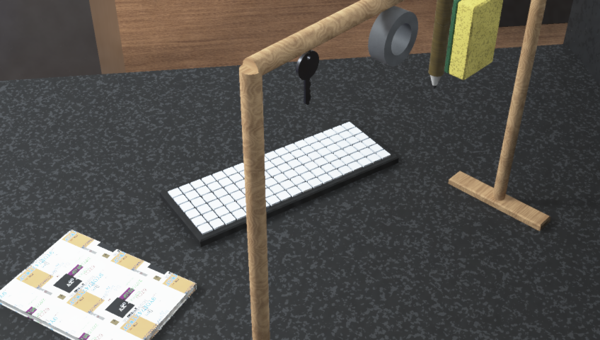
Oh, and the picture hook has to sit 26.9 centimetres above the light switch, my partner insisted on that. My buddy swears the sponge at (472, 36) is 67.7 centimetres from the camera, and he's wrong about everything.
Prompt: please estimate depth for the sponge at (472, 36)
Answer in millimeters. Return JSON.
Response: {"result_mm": 904}

